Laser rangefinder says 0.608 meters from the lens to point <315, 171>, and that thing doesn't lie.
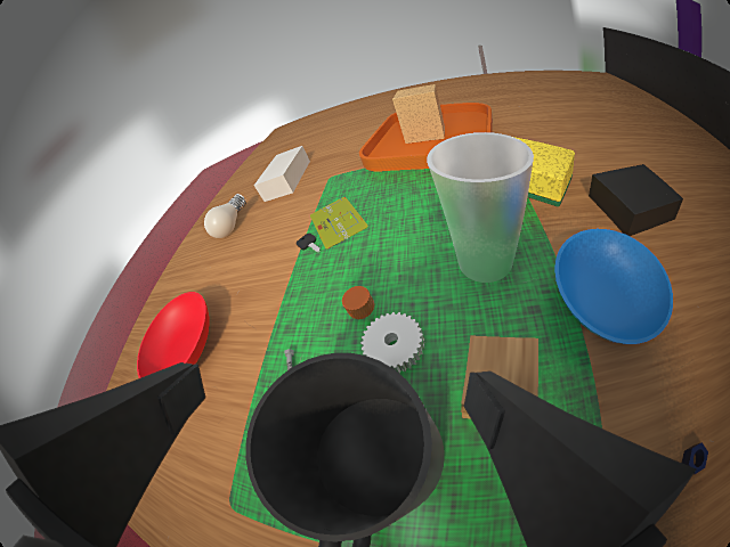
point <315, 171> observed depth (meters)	0.608
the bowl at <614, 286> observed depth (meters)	0.212
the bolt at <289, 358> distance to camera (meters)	0.29
